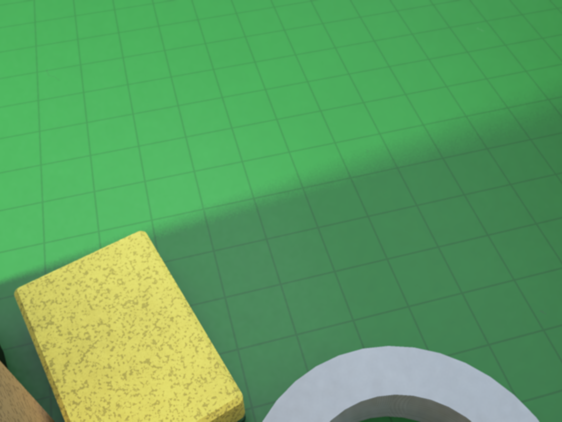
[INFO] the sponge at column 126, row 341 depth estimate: 235 mm
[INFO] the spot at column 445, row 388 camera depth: 226 mm
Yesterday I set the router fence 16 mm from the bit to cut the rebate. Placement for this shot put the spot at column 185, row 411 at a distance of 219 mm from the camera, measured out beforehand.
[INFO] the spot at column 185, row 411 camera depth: 219 mm
